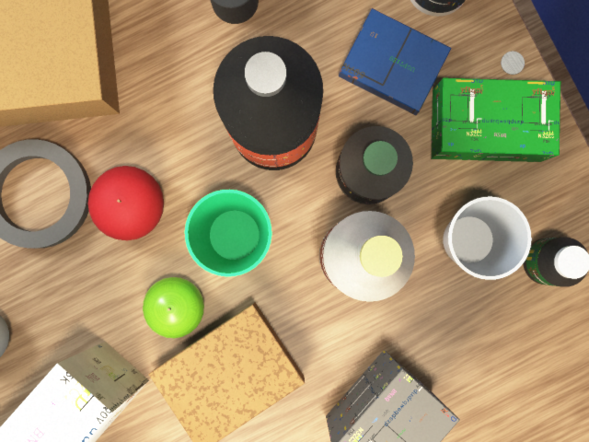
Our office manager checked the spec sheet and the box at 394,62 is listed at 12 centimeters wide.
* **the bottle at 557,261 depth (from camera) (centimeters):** 125
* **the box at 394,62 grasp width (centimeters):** 12
